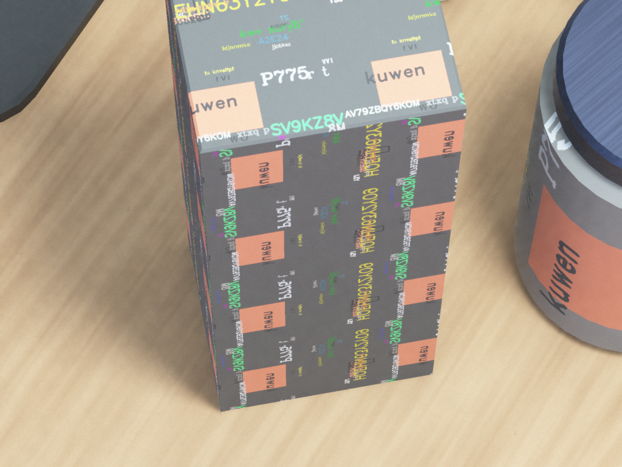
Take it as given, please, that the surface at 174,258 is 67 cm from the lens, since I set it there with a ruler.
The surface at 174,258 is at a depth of 67 cm.
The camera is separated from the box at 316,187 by 54 cm.
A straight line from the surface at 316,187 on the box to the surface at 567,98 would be 7 cm long.
